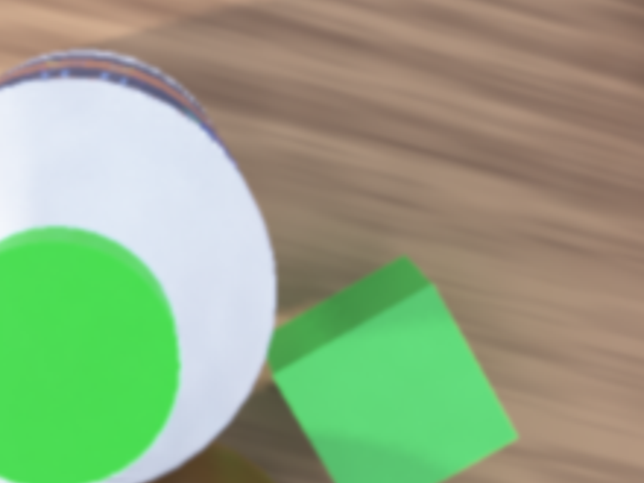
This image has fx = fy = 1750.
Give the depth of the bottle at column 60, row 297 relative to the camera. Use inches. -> 8 in.
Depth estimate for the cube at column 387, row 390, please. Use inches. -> 13.1 in.
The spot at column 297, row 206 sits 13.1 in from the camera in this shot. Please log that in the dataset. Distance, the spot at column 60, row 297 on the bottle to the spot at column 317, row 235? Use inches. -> 5.9 in.
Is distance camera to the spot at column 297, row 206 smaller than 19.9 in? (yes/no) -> Yes.
